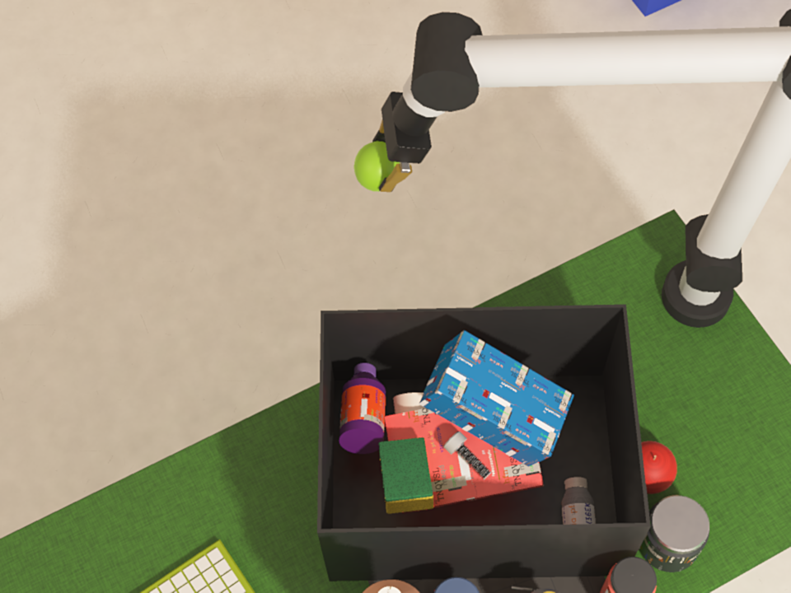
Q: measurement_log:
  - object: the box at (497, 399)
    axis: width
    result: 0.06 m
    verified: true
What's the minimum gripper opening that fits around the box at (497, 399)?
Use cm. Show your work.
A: Actual size = 6.0 cm (given)
So the width is 6.0 cm.
